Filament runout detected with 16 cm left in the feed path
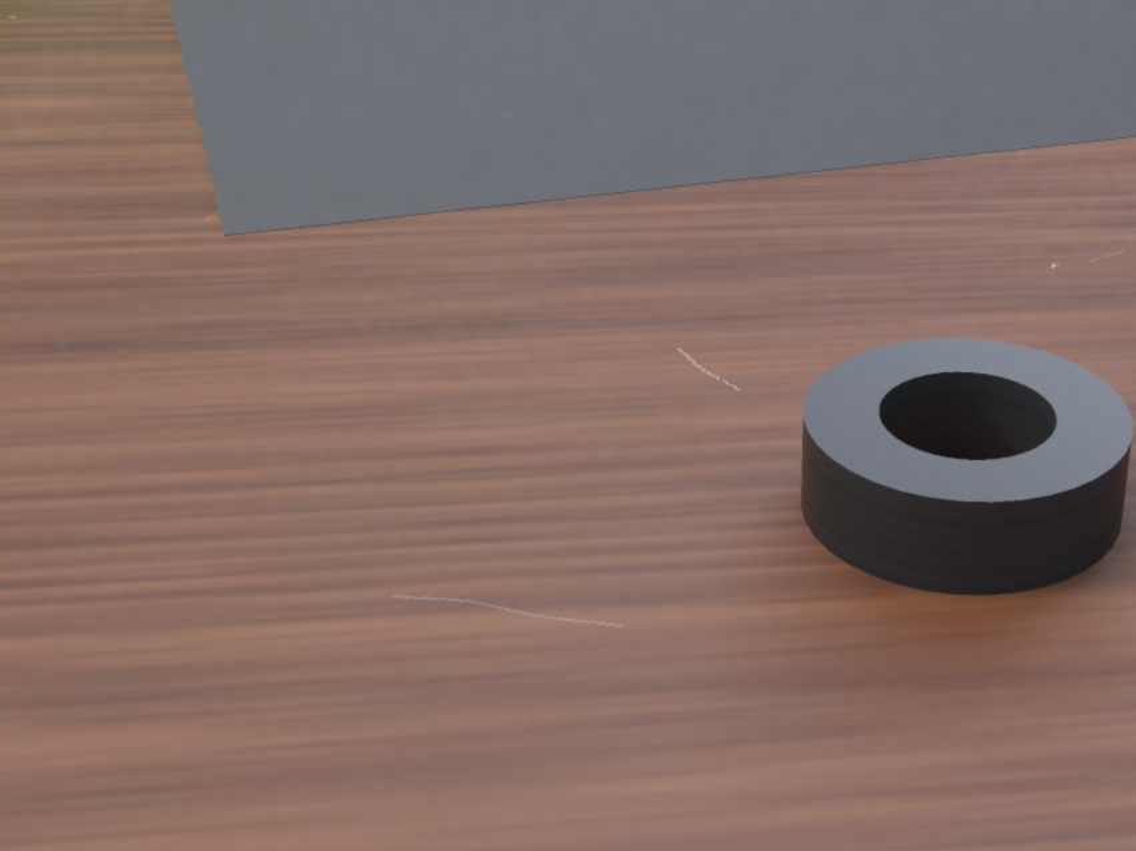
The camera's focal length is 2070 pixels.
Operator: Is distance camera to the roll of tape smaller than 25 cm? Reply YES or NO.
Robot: NO.
